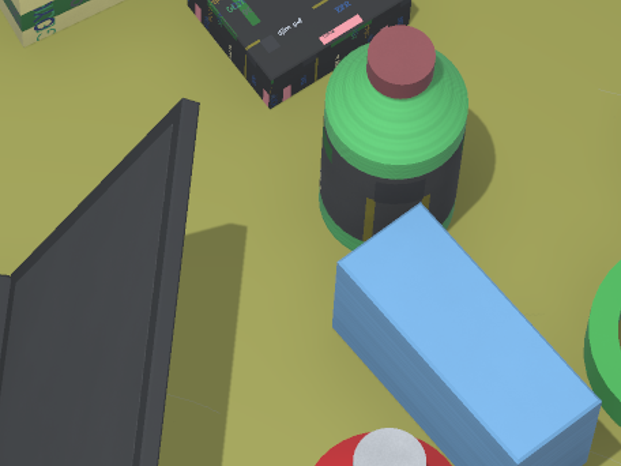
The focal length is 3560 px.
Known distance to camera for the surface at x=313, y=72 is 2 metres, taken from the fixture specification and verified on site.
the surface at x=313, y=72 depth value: 2 metres.
